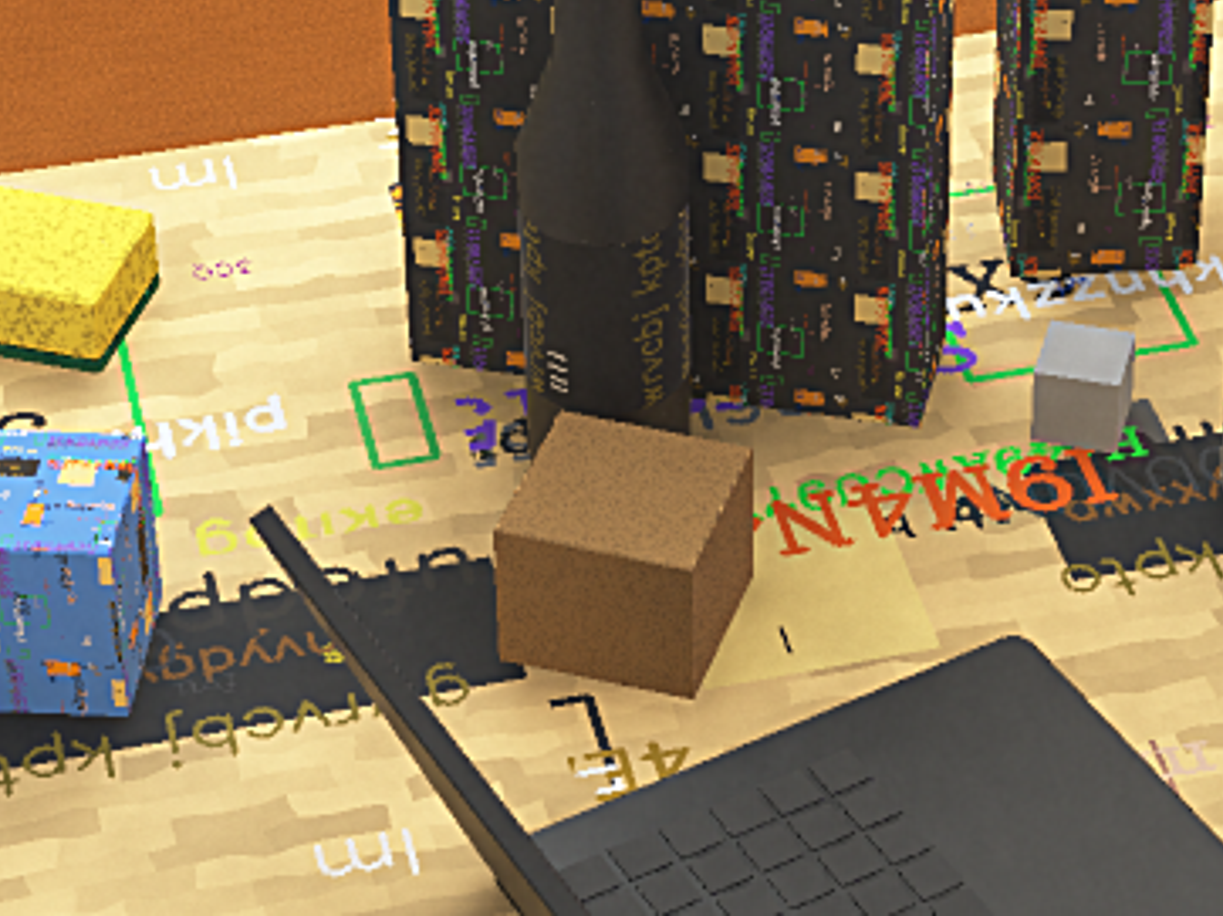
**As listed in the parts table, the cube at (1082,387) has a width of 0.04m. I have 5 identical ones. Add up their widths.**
0.2m

